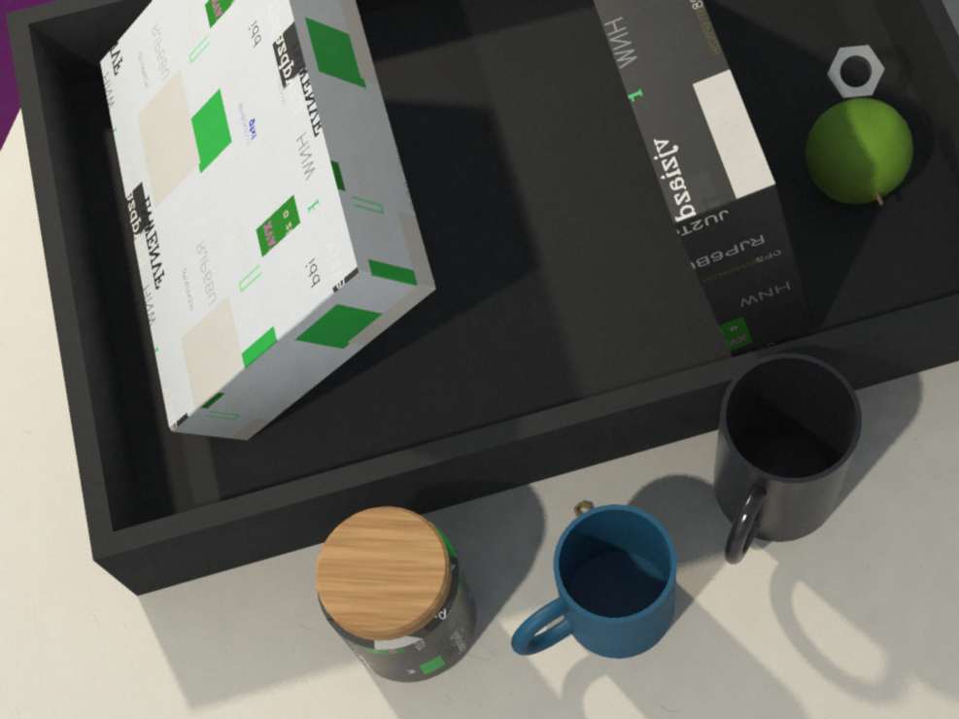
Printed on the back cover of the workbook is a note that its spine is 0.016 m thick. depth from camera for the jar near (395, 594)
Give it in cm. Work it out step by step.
True span ≈ 7.7 cm
Edge pixels: (342, 639), (452, 548)
Span in pixels = √((452 - 342)² + (639 - 548)²) = 143 px
Focal length ≈ 1430 px
Distance from the camera = focal length · true span / span in pixels = 1430 · 7.7 / 143 = 77.0 cm
